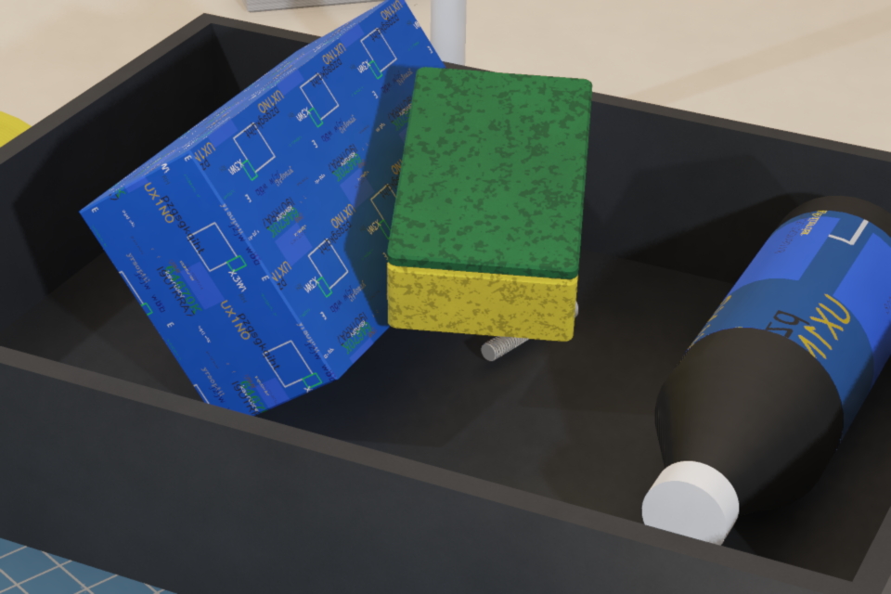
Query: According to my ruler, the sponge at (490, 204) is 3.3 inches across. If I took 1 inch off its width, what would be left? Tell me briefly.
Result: It works out to 2.3 inches.
